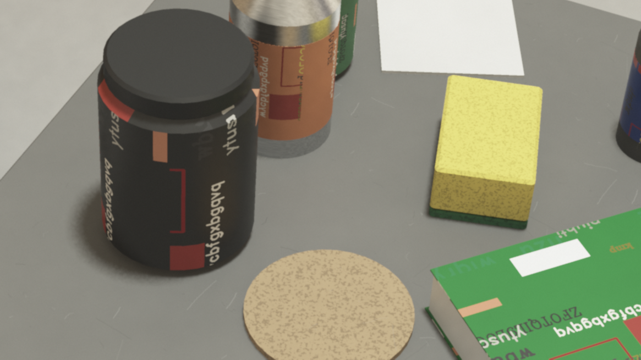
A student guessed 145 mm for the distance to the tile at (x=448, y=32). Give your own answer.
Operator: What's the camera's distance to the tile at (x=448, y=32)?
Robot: 1162 mm.
